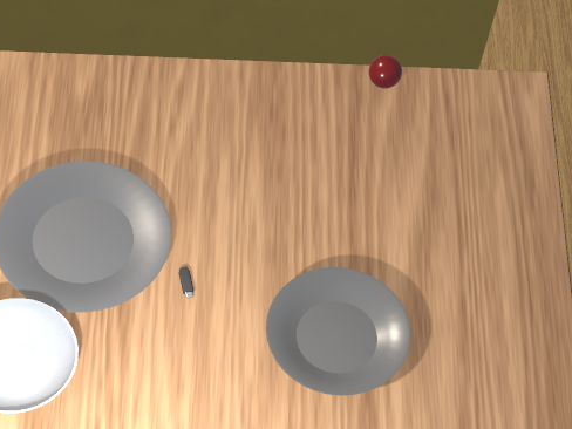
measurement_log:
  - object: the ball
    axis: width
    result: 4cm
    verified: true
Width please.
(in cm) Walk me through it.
Physical span ≈ 4.0 cm (from the question)
Answer: 4.0 cm
